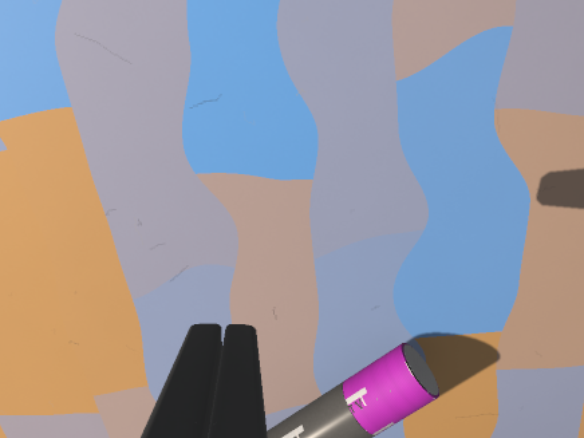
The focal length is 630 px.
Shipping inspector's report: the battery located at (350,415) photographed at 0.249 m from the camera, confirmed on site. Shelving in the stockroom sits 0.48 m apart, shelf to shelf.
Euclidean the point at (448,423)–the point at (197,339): 0.179 m.
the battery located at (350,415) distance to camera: 0.249 m.
